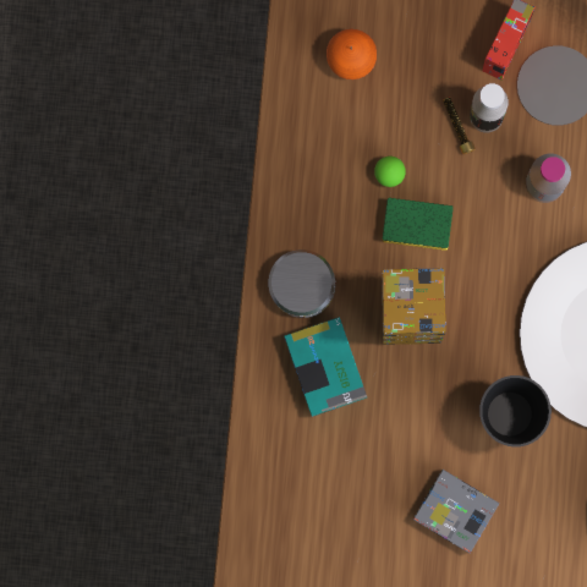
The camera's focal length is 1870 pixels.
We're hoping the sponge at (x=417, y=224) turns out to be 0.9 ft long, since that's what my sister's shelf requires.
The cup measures 0.3 ft across.
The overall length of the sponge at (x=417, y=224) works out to 0.3 ft.
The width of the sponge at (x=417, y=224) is 0.2 ft.
